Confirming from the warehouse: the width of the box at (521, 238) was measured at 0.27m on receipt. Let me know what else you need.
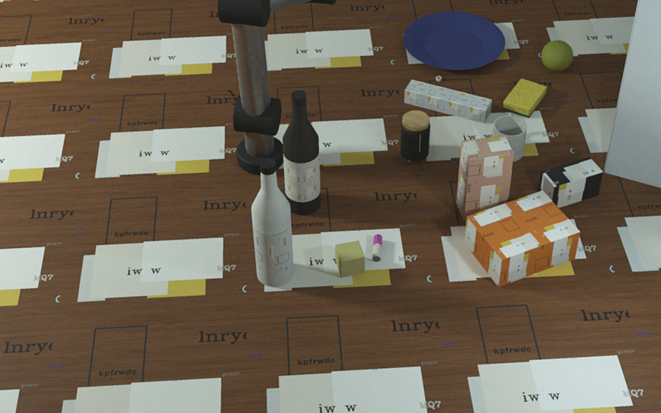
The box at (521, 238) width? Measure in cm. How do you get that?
True span ≈ 27.0 cm, as given
There's nothing to calculate: the width is 27.0 cm.
